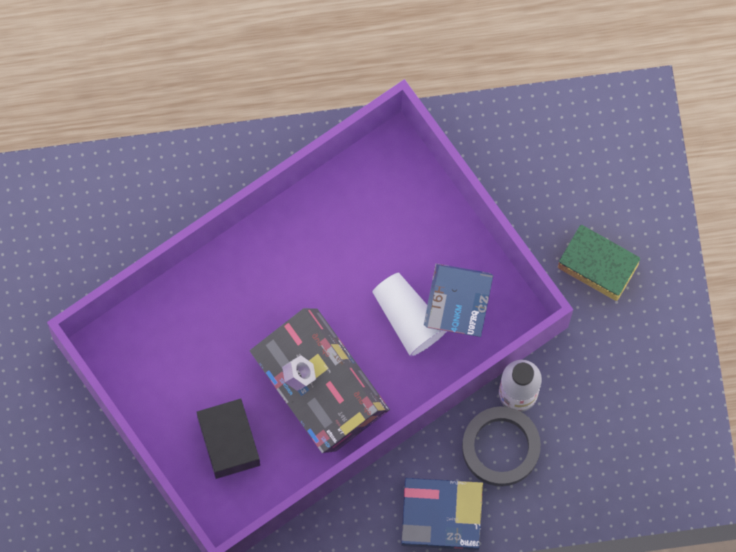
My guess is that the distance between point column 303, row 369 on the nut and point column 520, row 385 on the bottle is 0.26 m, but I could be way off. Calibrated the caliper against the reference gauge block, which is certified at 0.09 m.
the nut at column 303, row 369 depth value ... 5.39 m
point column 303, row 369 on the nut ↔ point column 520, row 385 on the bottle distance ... 0.3 m
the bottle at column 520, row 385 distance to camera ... 5.35 m
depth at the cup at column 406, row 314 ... 5.44 m
